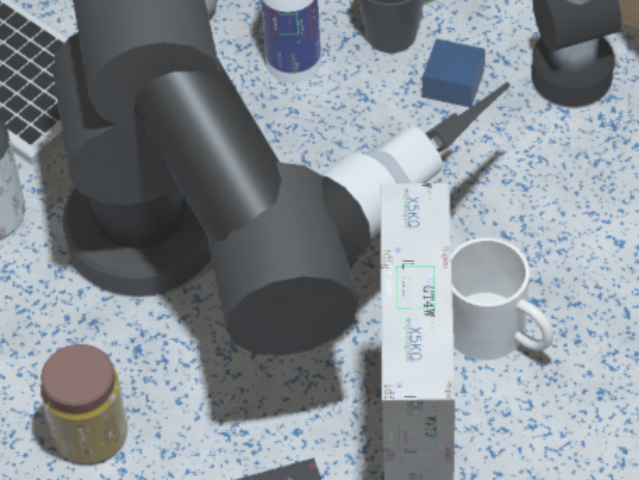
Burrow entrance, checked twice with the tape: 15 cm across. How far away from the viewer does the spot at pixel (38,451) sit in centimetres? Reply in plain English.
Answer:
The camera is 200 cm from the spot at pixel (38,451).
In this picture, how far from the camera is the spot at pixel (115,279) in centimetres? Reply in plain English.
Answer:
Roughly 208 cm.
